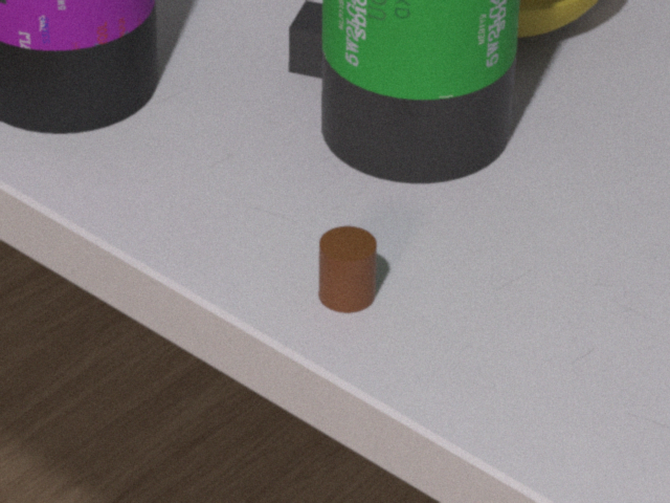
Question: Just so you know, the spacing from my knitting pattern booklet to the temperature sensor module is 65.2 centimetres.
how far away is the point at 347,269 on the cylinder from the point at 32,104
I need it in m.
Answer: 0.166 m

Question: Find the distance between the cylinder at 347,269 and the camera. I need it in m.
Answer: 0.957 m

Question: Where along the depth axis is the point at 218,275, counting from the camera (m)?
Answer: 0.986 m

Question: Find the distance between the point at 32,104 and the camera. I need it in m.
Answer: 1.047 m

